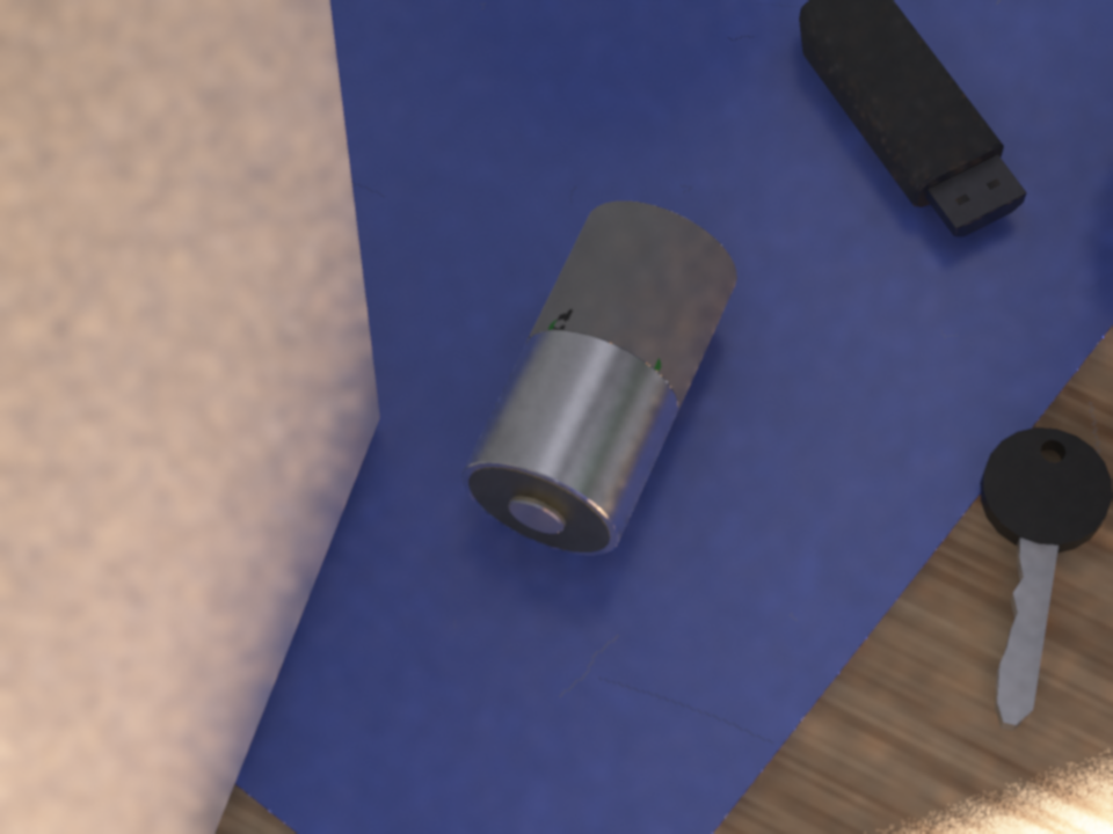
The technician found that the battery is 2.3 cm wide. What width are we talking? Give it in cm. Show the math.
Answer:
True size = 2.3 cm (given)
Answer: 2.3 cm
